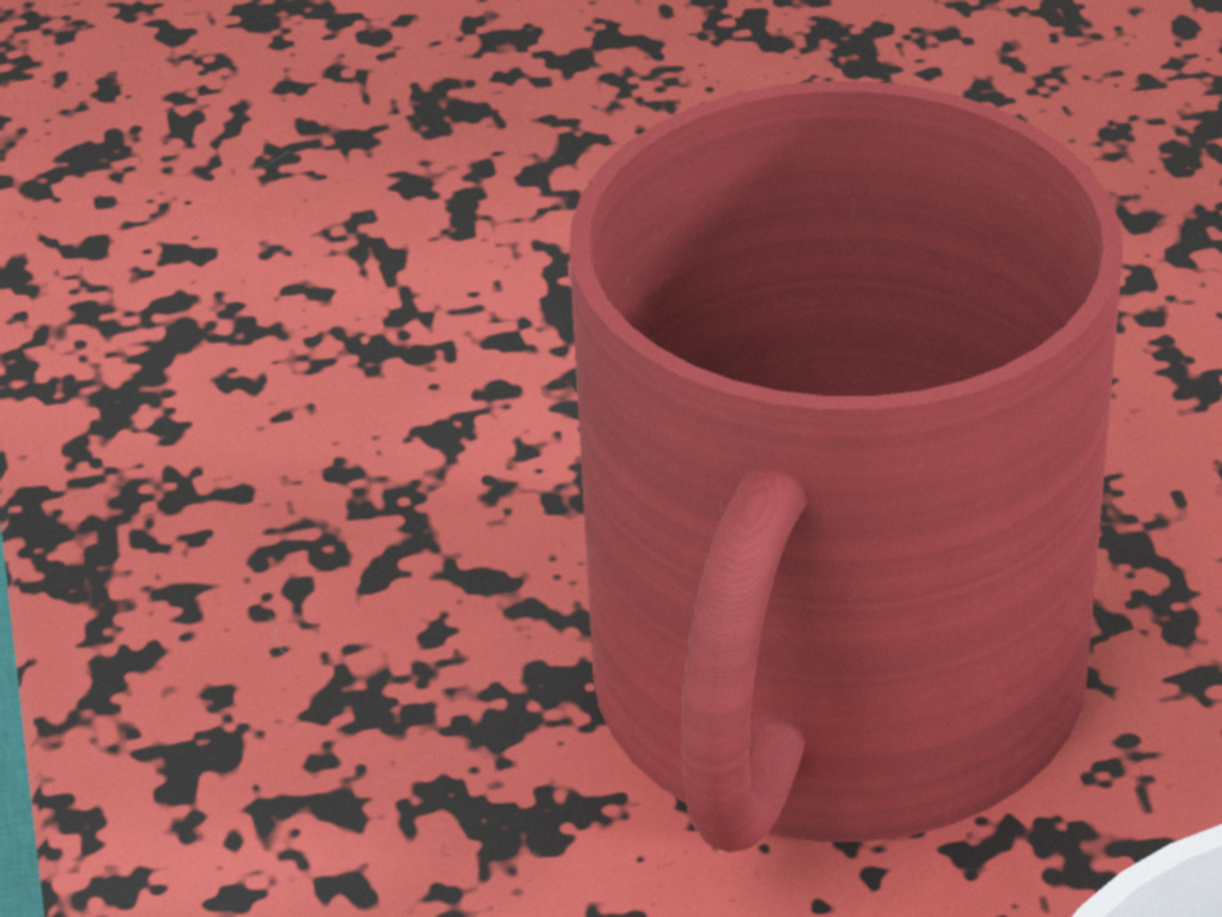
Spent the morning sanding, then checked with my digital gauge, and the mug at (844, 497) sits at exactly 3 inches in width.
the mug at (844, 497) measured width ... 3 inches
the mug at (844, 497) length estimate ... 4 inches
